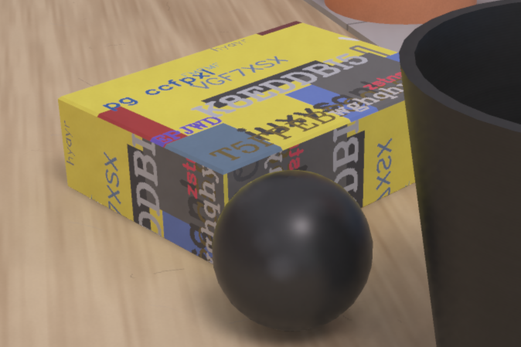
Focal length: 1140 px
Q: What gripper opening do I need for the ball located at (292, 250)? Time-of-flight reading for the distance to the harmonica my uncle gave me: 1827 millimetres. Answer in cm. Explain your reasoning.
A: Depth ≈ 26.6 cm
Edges: (235, 307), (348, 194)
Apparent size = √((348 − 235)² + (307 − 194)²) = 160 px
Real size = depth × apparent size / focal length = 26.6 × 160 / 1140 = 3.7 cm
